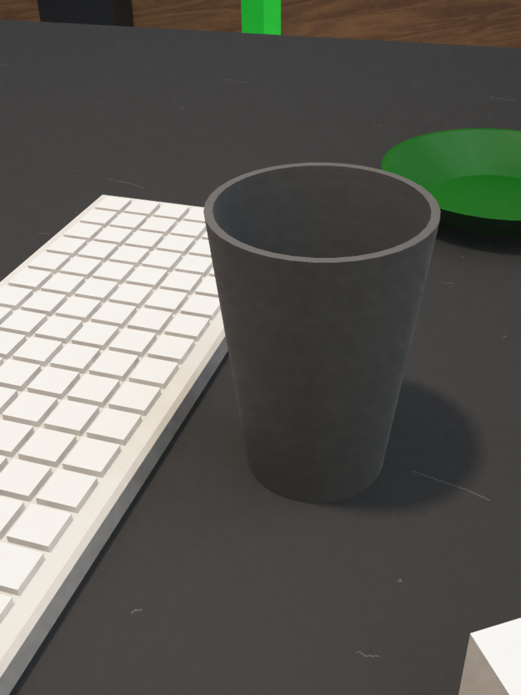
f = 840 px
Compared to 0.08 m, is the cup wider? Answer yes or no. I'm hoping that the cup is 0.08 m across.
No

